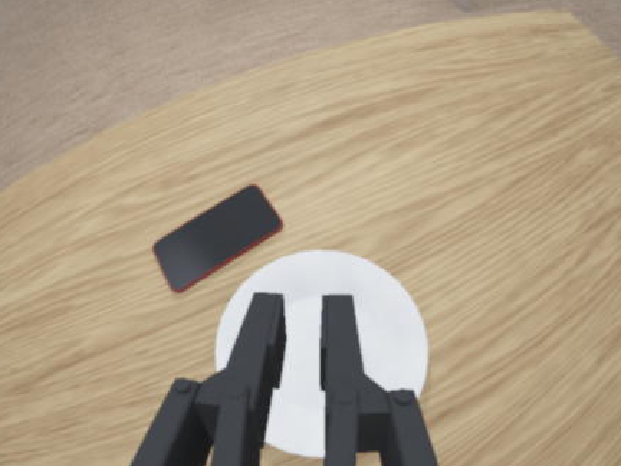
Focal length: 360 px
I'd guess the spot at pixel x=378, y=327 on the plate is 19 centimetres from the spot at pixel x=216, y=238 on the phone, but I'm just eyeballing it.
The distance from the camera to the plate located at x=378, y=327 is 35.2 centimetres.
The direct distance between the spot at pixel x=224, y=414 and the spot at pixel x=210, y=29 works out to 195.1 centimetres.
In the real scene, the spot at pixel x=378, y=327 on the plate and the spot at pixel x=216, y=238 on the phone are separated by 20.1 centimetres, point to point.
